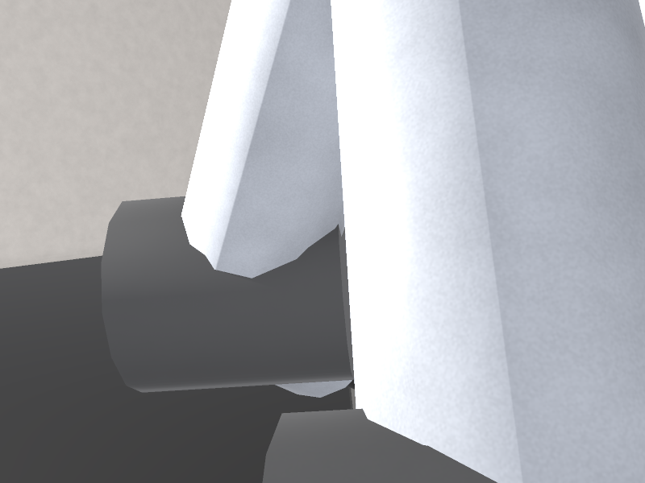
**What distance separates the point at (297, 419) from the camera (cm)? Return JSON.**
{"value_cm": 13.5}

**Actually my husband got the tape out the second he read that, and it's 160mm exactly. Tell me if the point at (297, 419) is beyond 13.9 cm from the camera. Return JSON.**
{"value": true}

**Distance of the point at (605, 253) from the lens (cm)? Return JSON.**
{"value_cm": 13.8}

